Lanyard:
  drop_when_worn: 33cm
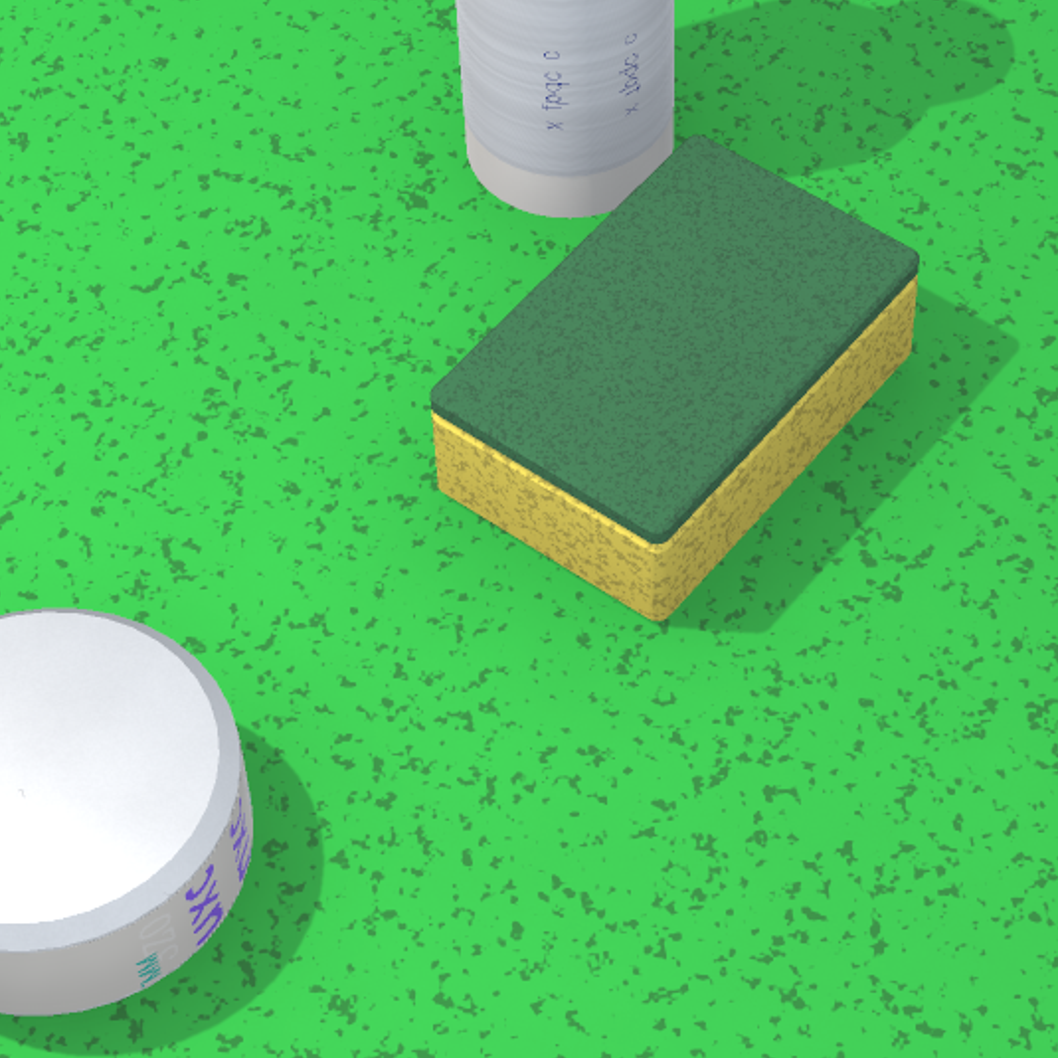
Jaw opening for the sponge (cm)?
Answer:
about 7.3 centimetres
